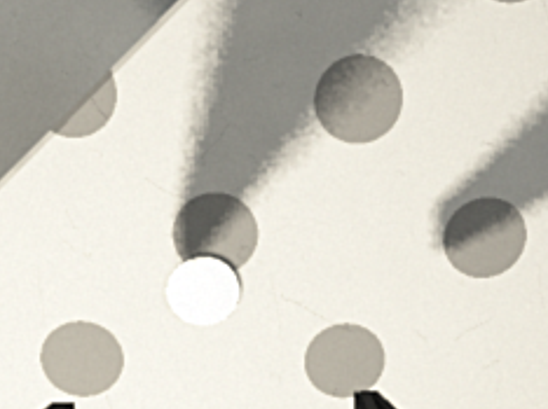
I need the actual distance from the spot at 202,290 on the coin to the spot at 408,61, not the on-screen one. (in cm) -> 8.6 centimeters
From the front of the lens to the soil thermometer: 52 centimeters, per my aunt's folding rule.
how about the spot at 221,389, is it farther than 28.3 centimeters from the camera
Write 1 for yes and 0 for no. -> 0
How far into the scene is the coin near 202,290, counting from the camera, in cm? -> 19.1 centimeters
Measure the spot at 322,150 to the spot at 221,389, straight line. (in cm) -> 7.8 centimeters
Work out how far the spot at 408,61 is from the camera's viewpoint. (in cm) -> 18 centimeters
